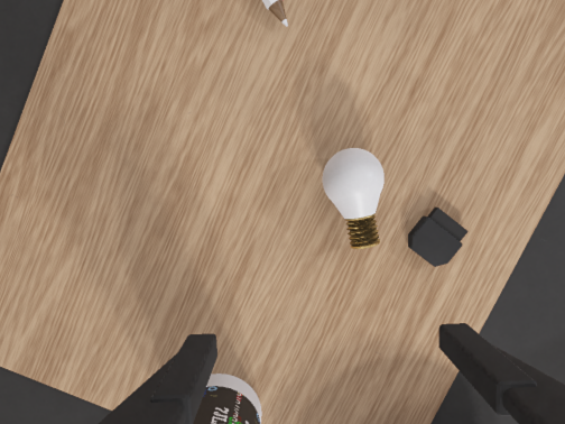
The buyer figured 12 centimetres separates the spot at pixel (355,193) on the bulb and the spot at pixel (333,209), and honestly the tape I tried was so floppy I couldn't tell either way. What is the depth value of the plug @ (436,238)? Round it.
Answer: 24 centimetres
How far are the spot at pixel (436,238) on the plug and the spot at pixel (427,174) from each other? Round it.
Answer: 4 centimetres
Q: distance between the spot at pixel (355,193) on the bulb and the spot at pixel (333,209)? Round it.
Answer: 3 centimetres
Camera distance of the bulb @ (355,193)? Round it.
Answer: 21 centimetres
